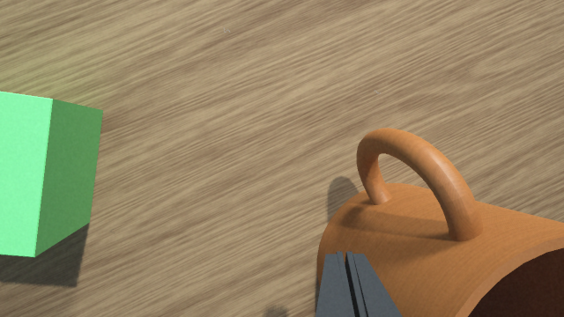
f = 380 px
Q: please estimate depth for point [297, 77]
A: 19.9 centimeters.
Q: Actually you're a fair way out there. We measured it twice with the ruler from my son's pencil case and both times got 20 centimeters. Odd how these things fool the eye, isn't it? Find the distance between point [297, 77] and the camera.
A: 20 centimeters.
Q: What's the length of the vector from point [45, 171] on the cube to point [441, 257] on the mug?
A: 13.6 centimeters.
